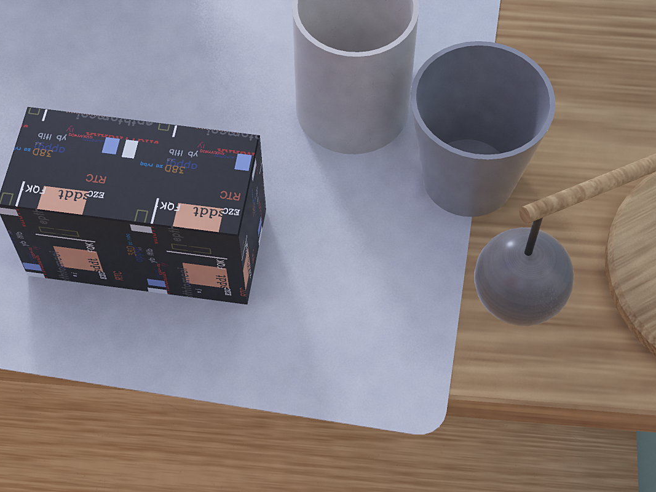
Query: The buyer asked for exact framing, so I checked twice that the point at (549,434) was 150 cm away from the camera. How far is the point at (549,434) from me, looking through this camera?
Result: 150 cm.
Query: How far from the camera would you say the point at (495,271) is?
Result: 51 cm.
